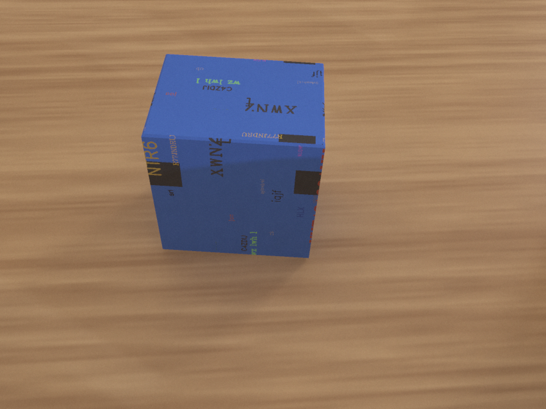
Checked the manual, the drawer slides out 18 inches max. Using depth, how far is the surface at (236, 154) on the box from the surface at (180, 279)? Roughly 2.6 inches.
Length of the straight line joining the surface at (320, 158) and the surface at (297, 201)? Roughly 1 inch.
